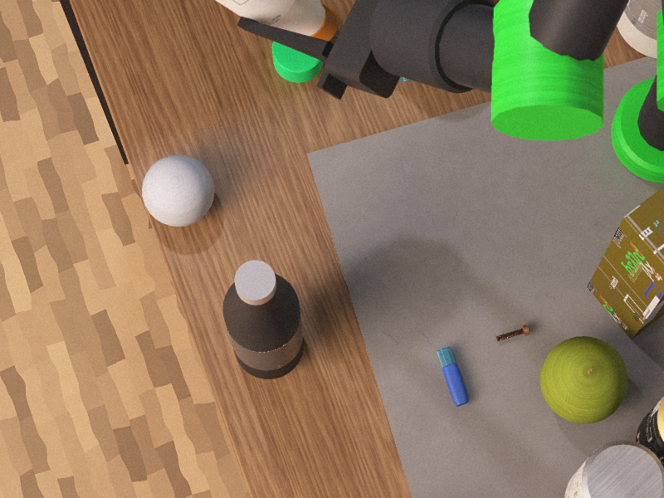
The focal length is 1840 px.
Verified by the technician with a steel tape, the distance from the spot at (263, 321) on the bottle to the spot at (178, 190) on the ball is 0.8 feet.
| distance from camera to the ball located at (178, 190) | 6.4 feet. |
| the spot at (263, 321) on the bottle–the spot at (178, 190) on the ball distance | 0.8 feet. |
